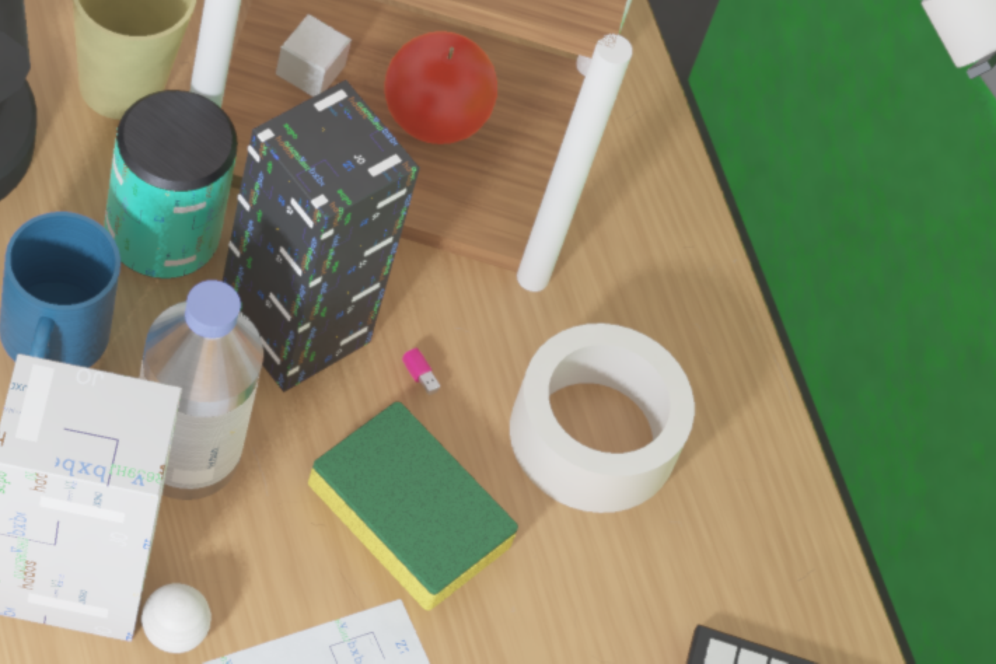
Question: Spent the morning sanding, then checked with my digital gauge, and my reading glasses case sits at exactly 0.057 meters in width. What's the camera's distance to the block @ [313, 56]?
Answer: Roughly 2.05 meters

